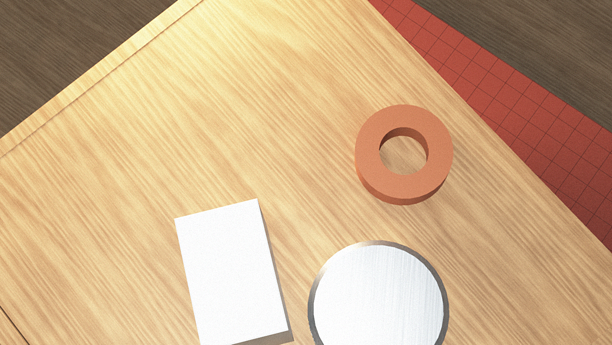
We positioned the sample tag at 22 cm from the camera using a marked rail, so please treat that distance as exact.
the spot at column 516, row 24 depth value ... 193.4 cm
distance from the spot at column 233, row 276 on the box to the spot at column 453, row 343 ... 15.2 cm
